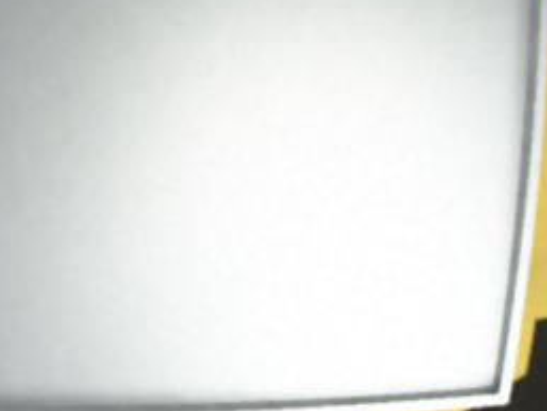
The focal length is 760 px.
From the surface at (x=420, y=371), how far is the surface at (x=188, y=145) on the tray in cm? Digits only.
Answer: 15
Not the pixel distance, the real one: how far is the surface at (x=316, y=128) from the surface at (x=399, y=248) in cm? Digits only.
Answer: 6.5
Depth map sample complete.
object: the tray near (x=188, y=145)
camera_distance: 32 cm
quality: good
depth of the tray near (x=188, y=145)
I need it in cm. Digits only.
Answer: 32
